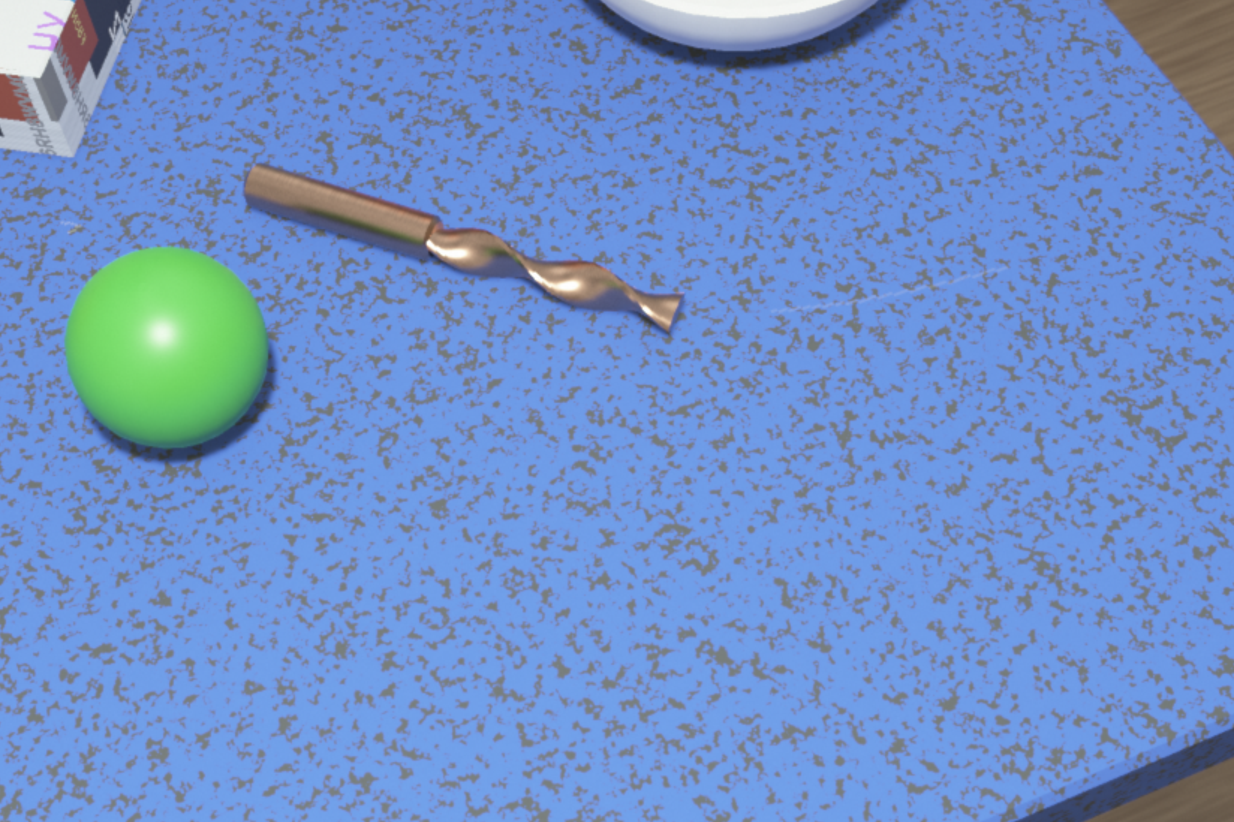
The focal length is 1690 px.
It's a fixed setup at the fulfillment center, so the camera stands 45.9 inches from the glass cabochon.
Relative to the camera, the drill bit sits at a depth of 15.2 inches.
